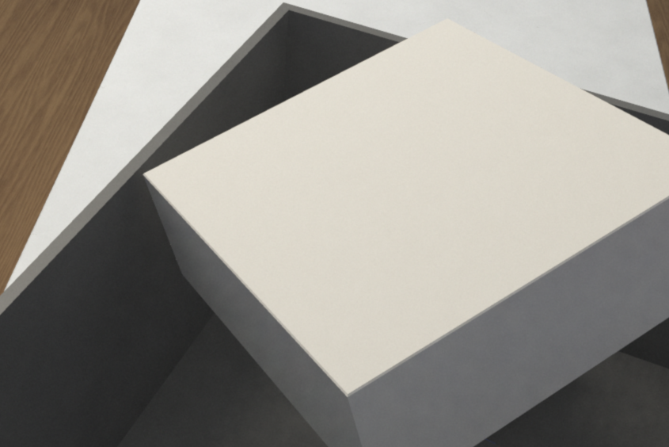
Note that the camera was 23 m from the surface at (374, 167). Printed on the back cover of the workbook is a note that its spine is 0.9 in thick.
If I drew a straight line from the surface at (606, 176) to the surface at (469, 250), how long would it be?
3.3 in

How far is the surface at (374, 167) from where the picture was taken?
It looks closer to 23.2 in, so I'd double-check that 23 m.

